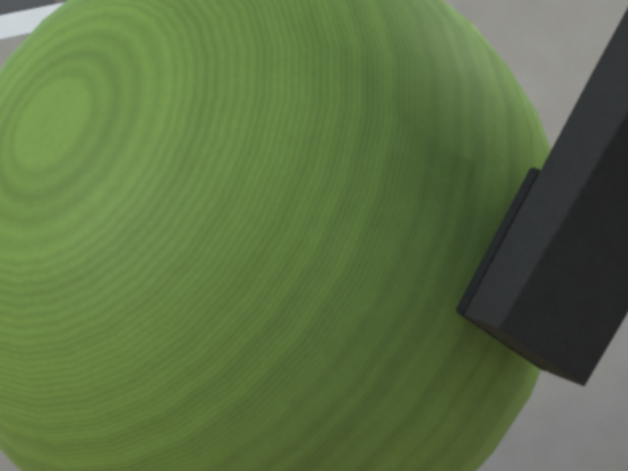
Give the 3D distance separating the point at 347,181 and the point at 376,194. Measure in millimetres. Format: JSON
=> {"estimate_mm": 3}
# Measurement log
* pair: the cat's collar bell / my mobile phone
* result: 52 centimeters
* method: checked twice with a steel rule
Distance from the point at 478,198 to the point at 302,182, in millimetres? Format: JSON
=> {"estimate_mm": 18}
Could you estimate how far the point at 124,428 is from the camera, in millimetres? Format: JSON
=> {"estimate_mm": 290}
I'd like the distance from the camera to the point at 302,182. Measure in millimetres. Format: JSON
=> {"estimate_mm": 284}
